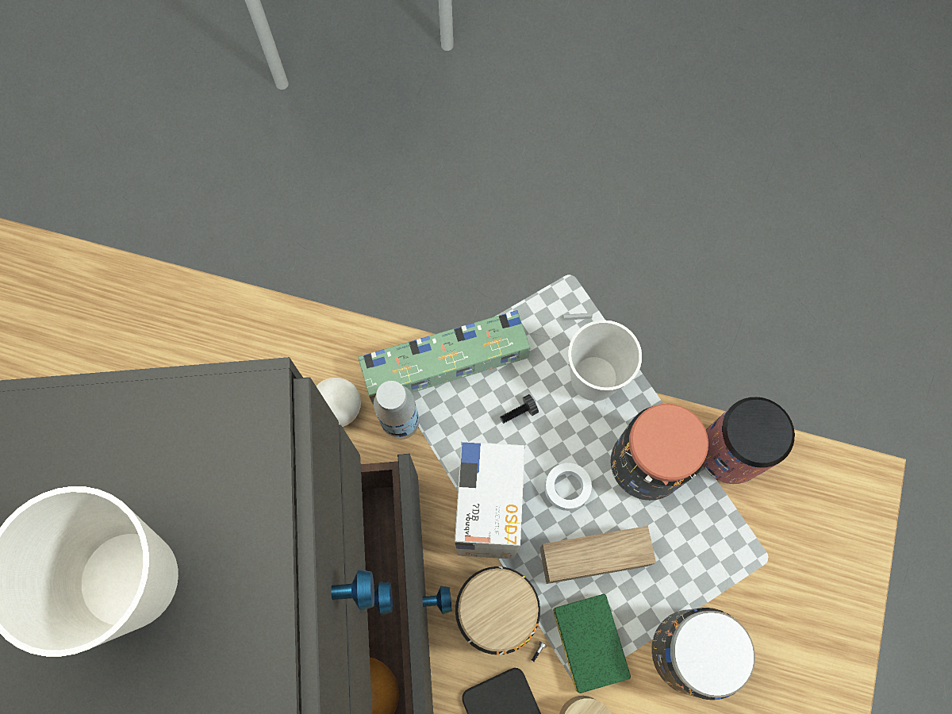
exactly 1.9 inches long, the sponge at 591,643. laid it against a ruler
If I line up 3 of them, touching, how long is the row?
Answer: 5.7 inches.
